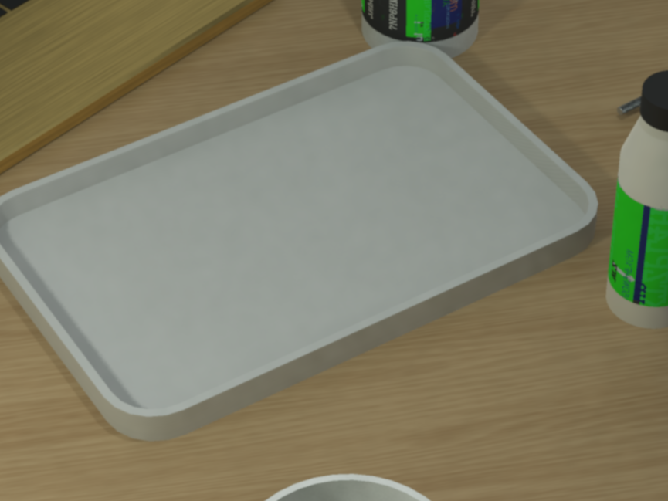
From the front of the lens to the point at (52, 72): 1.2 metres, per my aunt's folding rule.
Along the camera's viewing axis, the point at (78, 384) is 1.04 metres out.
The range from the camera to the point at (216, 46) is 1.24 metres.
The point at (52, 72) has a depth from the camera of 1.2 metres.
